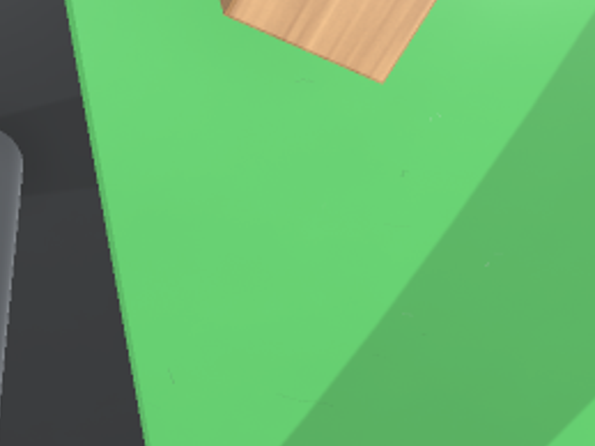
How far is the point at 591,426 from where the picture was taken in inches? roughly 16.5 inches
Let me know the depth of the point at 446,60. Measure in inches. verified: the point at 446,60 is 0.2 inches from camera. Roughly 12.8 inches. The 0.2 inches figure must have the wrong number or unit.
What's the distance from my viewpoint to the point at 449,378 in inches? roughly 15.6 inches
